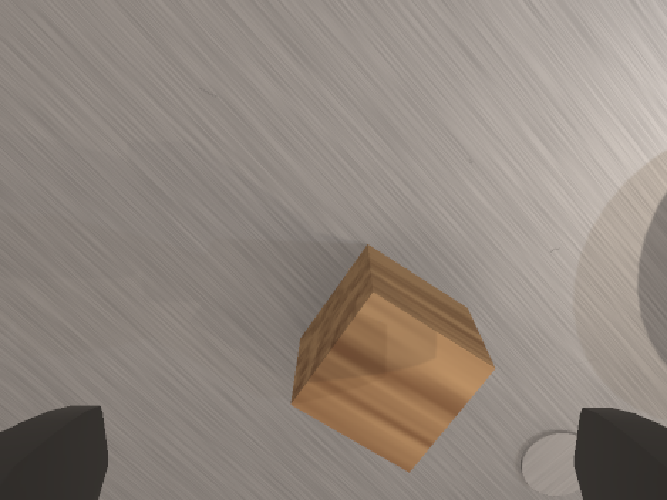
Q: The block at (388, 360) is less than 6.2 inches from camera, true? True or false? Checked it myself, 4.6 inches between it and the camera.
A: true
